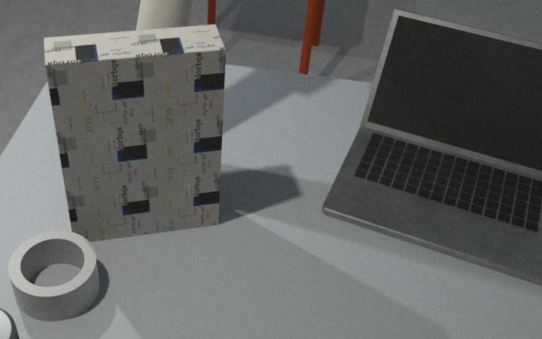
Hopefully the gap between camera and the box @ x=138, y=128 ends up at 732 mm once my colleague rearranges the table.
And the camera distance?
818 mm
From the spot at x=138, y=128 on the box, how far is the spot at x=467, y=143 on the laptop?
538 mm
